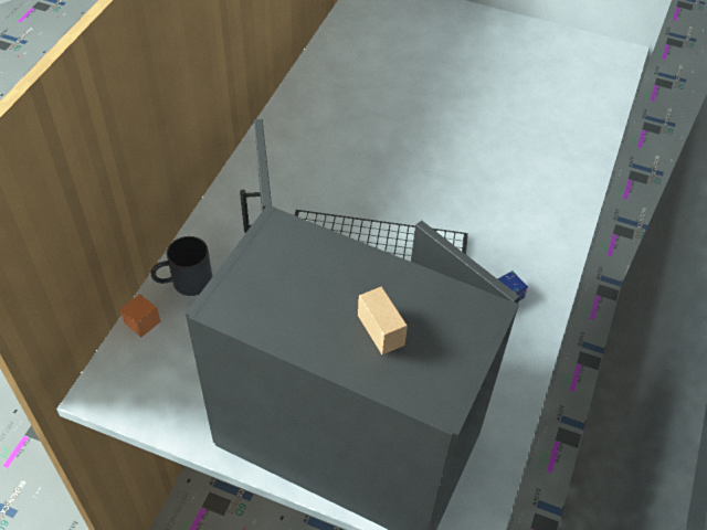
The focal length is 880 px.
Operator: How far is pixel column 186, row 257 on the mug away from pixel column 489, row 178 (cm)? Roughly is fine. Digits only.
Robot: 67
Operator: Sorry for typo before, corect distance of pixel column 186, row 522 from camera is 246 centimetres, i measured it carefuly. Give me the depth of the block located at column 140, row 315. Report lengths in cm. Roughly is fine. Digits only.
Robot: 167
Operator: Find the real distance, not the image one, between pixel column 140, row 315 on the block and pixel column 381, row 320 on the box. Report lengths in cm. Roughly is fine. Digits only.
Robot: 65
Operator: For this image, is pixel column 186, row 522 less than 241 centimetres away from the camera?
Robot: No
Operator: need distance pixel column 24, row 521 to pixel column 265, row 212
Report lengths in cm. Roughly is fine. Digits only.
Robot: 155
